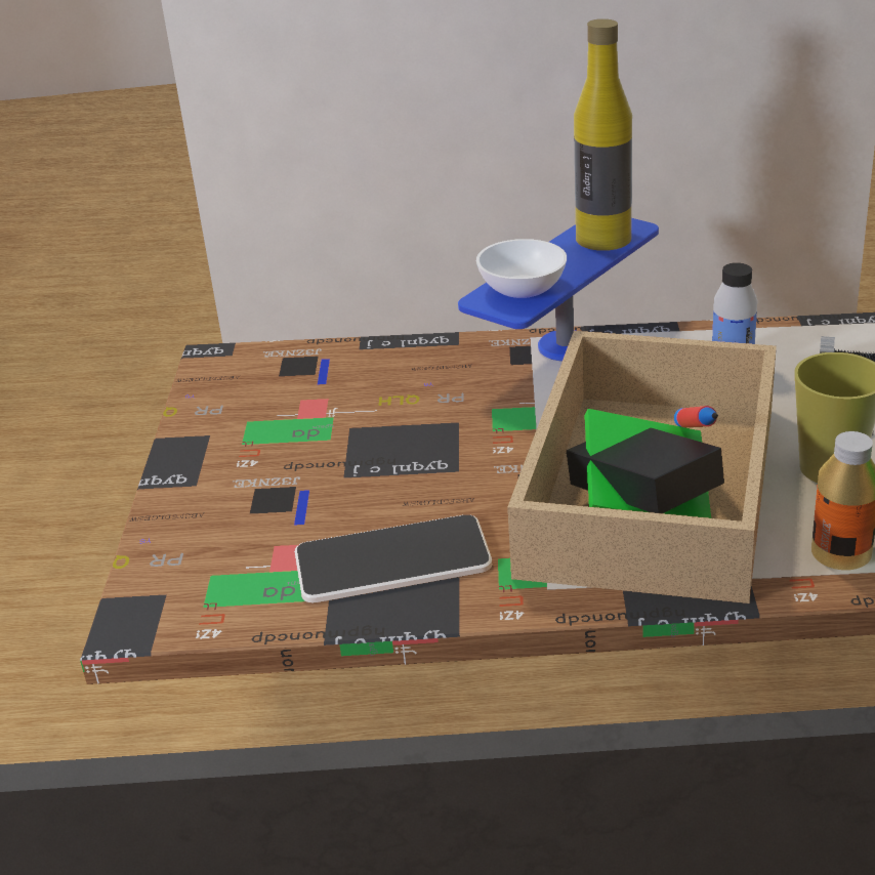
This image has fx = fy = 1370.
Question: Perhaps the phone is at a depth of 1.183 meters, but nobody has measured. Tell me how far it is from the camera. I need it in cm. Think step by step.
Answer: Actual span ≈ 16.0 cm
Edge pixels: (298, 574), (484, 541)
Span in pixels = √((484 - 298)² + (574 - 541)²) = 189 px
Distance from the camera = focal length · actual span / span in pixels = 1370 · 16.0 / 189 = 116.0 cm
